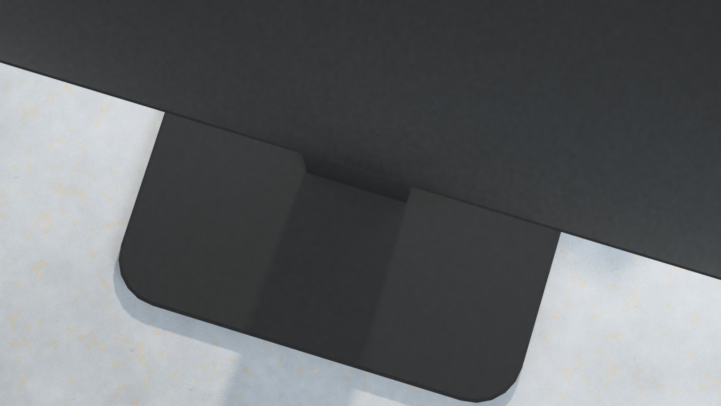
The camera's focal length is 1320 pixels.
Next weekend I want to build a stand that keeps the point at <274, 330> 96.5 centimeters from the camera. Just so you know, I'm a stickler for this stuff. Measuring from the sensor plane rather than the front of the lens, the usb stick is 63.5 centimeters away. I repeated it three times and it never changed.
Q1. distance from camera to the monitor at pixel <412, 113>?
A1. ~41.8 centimeters

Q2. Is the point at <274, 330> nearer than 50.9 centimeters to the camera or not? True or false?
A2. false

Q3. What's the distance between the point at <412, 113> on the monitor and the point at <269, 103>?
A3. ~7.7 centimeters

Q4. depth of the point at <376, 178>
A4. ~64.4 centimeters

